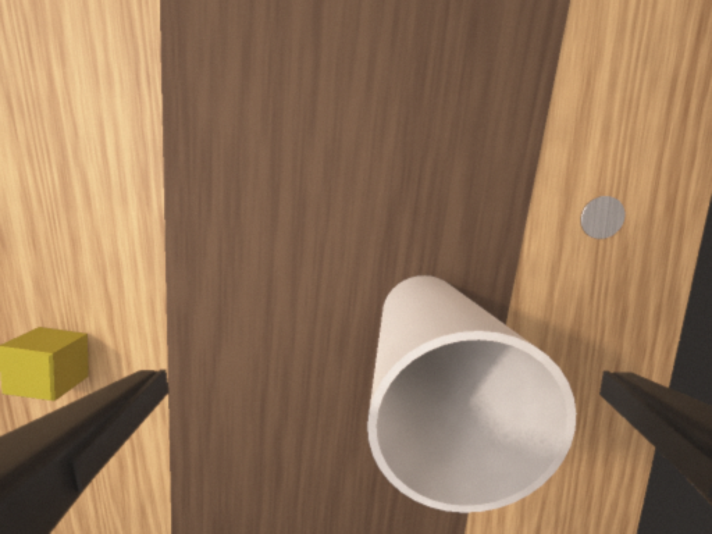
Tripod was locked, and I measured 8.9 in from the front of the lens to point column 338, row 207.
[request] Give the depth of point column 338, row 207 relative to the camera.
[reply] 8.9 in from the camera.
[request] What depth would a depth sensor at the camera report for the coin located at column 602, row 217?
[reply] That's 8.9 in.
